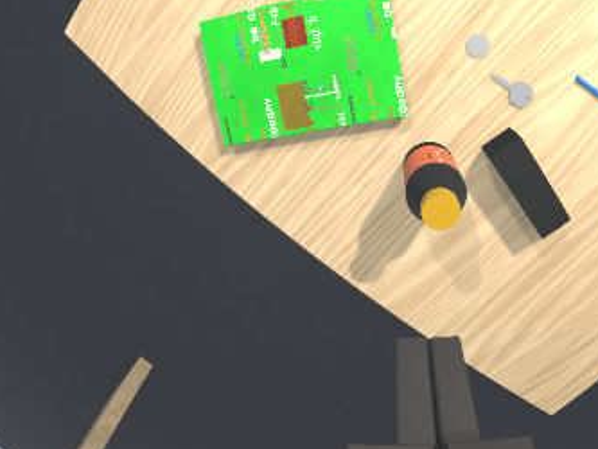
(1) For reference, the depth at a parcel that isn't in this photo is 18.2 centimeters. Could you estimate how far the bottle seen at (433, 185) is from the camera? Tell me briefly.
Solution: That's 32.4 centimeters.
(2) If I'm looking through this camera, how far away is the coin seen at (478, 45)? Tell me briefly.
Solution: I'd estimate 35.2 centimeters.
